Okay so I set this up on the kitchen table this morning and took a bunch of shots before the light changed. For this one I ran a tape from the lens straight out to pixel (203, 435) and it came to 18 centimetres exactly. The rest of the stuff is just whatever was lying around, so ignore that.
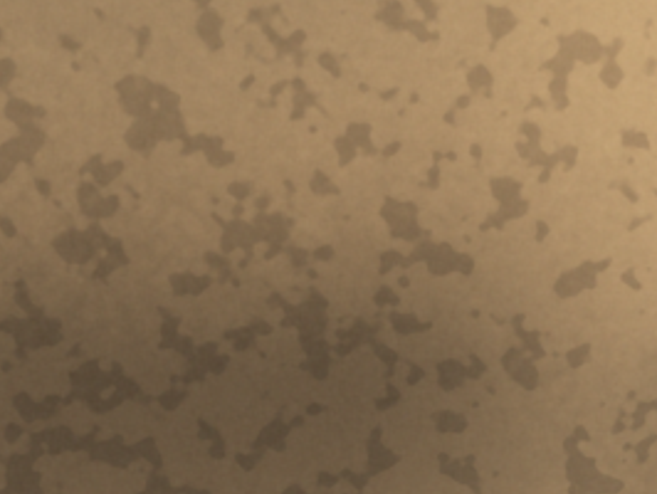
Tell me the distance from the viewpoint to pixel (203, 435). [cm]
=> 18 centimetres.
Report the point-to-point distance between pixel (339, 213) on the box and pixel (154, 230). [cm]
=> I get 2.5 centimetres.
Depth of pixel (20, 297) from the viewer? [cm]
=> 17.2 centimetres.
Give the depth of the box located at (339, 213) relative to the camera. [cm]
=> Depth: 17.1 centimetres.
